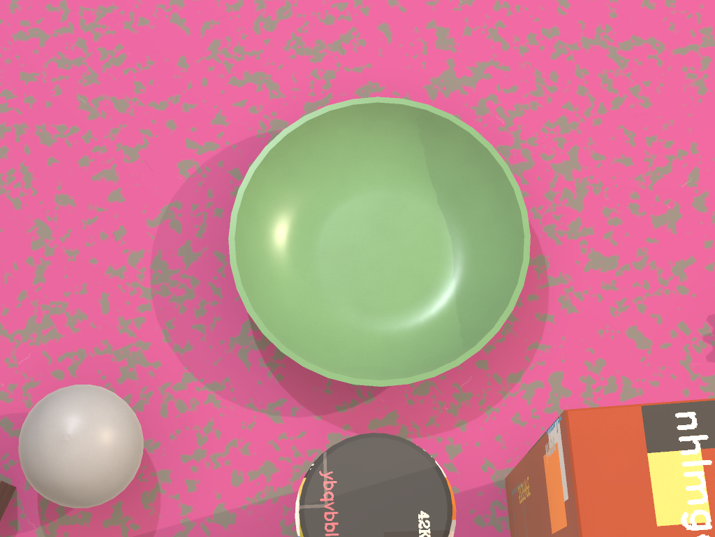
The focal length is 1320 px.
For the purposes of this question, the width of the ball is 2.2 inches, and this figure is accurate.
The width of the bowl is 5.8 inches.
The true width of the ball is 2.2 inches.
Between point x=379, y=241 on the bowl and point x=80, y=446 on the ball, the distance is 7.2 inches.
